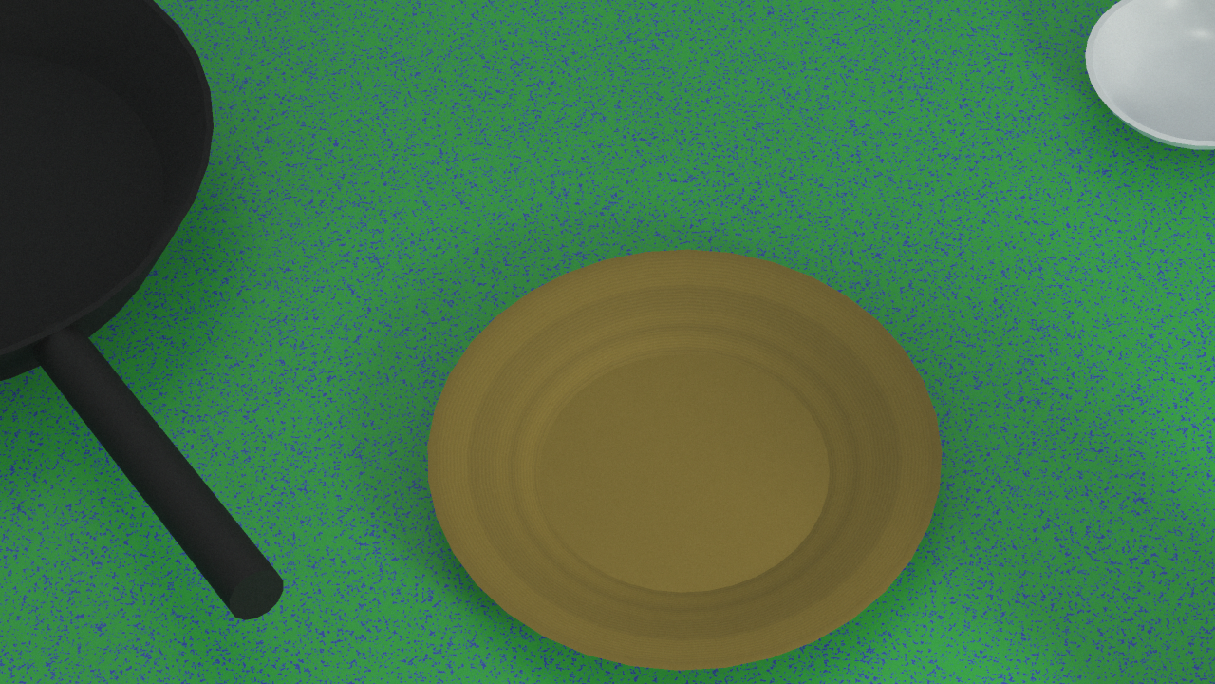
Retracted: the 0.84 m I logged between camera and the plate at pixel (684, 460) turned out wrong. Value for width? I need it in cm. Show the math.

Distance ≈ 108.0 cm
Edge pixels: (428, 460), (941, 460)
Apparent size = 941 - 428 = 513 px
Focal length ≈ 2770 px
Physical size = distance · apparent size / focal length = 108.0 · 513 / 2770 = 20.0 cm
